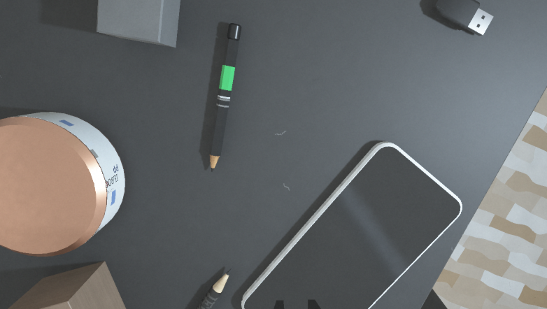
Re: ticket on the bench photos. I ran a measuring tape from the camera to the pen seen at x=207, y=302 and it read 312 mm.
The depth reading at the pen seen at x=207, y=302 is 312 mm.
